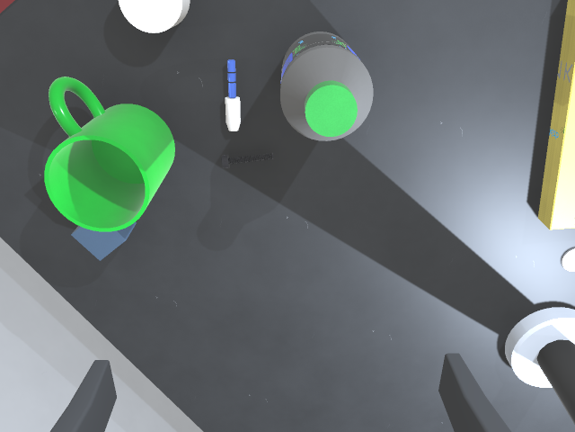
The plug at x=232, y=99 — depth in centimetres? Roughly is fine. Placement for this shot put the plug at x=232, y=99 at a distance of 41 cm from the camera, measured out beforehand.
41 cm

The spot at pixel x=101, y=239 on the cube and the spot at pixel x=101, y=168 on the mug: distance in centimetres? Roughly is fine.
~6 cm

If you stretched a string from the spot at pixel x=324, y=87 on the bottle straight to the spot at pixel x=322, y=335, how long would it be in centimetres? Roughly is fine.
~31 cm

